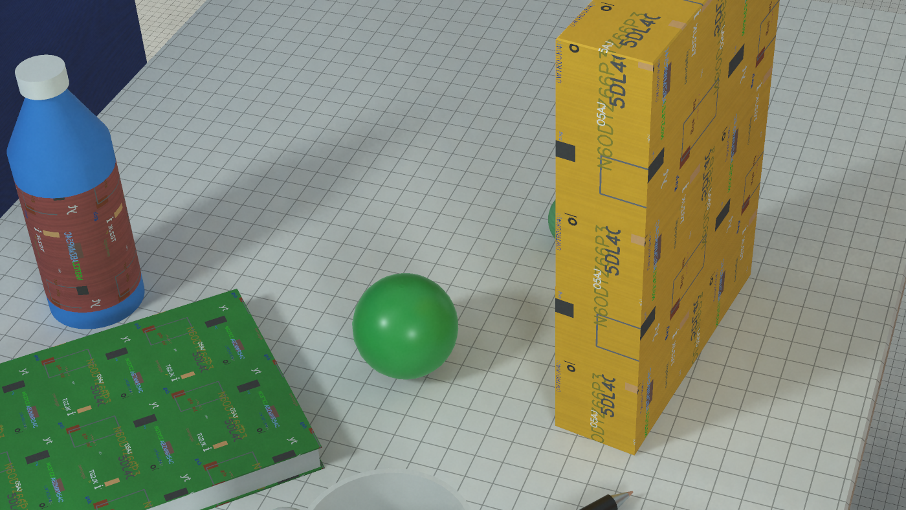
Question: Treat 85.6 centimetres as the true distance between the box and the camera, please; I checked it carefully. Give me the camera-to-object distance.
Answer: 85.6 centimetres

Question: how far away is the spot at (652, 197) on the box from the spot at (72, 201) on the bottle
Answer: 39.3 centimetres

